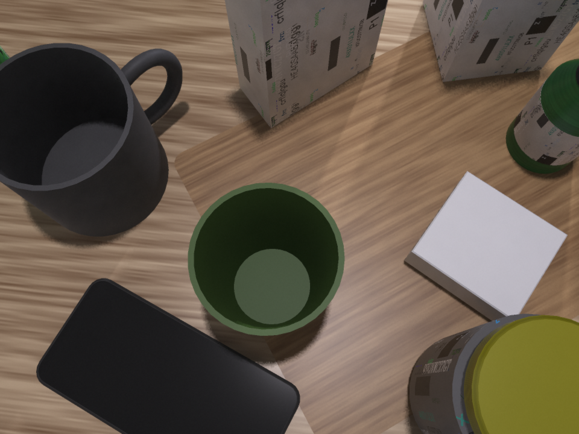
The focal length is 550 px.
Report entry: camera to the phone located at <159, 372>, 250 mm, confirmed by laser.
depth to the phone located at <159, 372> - 250 mm.
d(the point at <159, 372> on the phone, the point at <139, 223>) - 74 mm.
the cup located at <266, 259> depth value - 269 mm.
